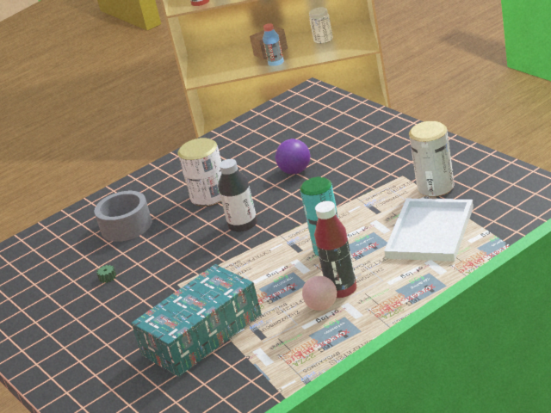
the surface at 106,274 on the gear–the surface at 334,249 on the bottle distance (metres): 0.44
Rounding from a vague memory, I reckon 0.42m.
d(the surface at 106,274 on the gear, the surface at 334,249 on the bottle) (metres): 0.44
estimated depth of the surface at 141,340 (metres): 1.83
